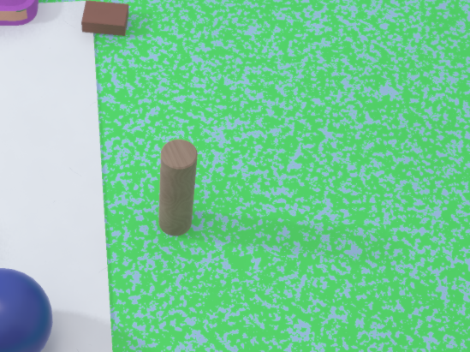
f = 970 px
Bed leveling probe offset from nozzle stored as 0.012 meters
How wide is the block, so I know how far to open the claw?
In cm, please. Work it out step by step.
Depth ≈ 79.7 cm
Endpoints: (83, 16), (127, 20)
Size in the image = √((127 - 83)² + (20 - 16)²) = 44 px
Physical size = depth · size in the image / focal length = 79.7 · 44 / 970 = 3.6 cm
